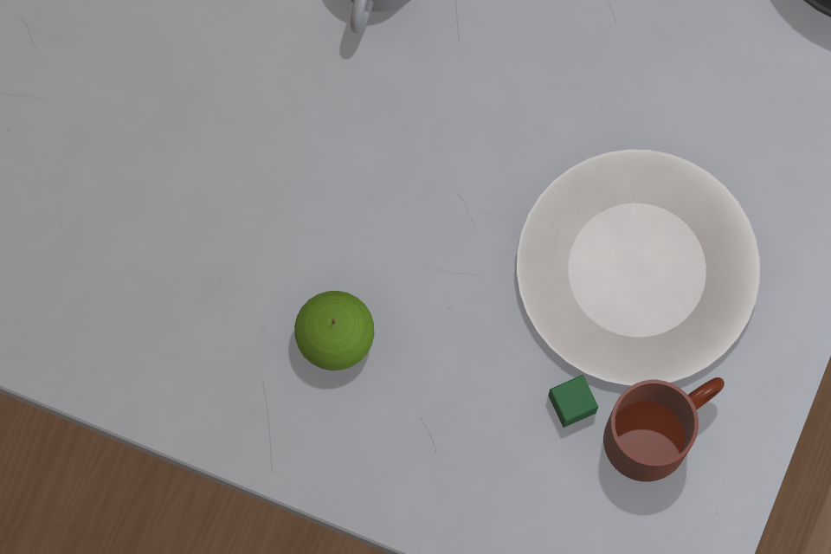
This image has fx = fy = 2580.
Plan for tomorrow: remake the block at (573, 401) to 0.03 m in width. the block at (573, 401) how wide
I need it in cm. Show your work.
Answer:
Depth ≈ 206.0 cm
Opposite edges: (555, 409), (591, 392)
Span in the image = √((591 - 555)² + (409 - 392)²) = 40 px
True span = depth × span in the image / focal length = 206.0 × 40 / 2580 = 3.2 cm
